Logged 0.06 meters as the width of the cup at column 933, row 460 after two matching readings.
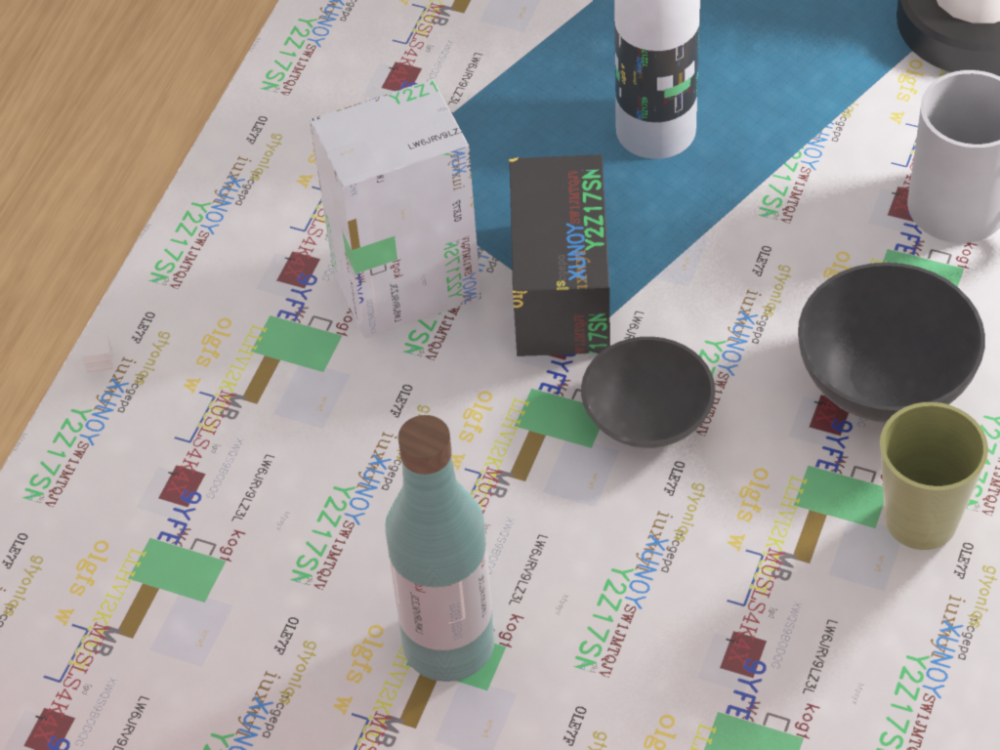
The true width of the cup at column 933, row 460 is 0.06 meters.
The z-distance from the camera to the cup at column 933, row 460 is 1.6 meters.
